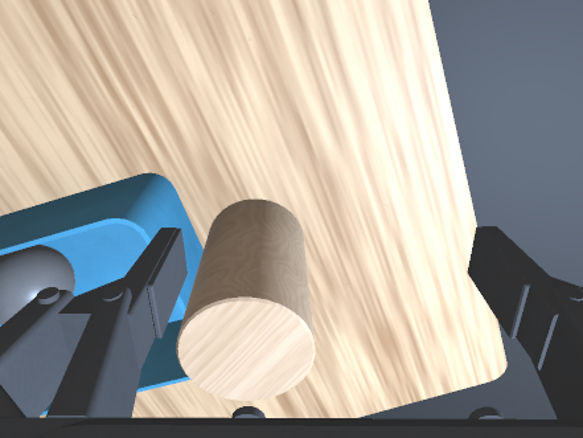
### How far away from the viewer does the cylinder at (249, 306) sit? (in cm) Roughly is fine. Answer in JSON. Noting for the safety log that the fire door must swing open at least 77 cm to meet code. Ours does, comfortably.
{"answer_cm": 15}

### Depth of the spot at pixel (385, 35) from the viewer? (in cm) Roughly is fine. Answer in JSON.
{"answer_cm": 19}

